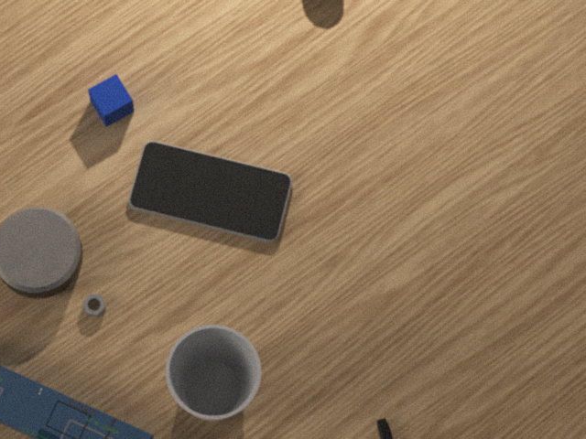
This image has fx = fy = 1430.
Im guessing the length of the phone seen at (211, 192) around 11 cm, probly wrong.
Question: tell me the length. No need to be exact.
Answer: 15 cm

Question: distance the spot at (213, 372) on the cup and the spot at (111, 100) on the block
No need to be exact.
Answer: 28 cm

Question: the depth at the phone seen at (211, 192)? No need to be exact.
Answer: 139 cm

